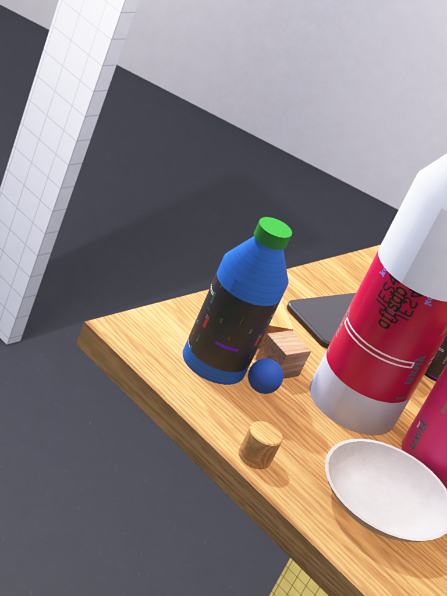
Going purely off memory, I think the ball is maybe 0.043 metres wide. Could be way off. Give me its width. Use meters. About 0.031 metres across.
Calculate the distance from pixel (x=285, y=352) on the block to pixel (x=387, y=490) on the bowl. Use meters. roughly 0.157 metres
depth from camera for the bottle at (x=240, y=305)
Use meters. Looks like 1.068 metres.
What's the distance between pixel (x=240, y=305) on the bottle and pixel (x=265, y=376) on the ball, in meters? That's roughly 0.076 metres.
